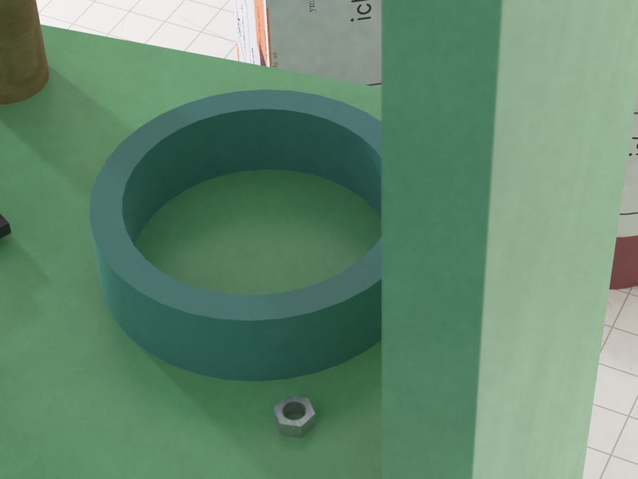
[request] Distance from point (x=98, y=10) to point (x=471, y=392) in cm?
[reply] Roughly 83.3 cm in a straight line.
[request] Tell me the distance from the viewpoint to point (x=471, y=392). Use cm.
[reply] About 28.5 cm.
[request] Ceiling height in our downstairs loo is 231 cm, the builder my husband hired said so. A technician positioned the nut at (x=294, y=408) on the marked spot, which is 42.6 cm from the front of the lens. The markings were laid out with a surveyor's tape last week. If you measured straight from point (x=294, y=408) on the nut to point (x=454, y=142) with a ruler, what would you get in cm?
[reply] It comes to 19.1 cm.
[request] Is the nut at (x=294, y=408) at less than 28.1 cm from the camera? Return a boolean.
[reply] false
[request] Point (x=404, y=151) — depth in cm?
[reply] It's 25.1 cm away.
